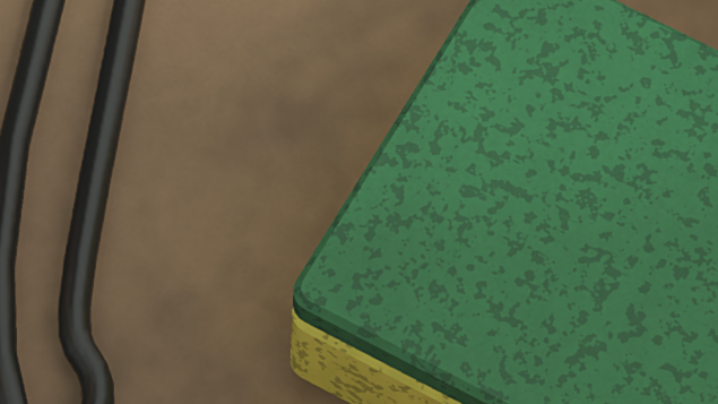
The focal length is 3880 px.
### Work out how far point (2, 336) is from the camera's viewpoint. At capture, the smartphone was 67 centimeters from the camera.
52.8 centimeters

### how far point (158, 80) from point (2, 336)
4.7 centimeters

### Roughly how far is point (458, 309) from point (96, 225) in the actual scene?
5.7 centimeters

